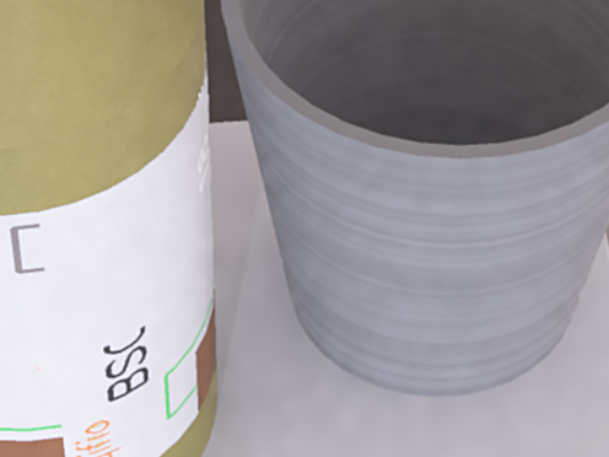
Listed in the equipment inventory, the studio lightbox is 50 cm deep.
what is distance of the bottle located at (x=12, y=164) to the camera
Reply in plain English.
It's roughly 40.7 cm from the lens.
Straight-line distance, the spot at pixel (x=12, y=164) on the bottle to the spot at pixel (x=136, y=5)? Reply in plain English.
Around 3.2 cm.
